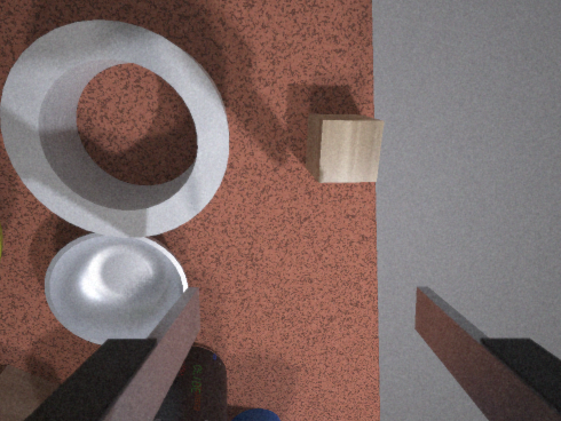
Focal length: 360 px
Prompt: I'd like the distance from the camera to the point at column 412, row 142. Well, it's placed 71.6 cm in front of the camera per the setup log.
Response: 71.6 cm.

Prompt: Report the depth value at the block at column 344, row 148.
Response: 15.1 cm.

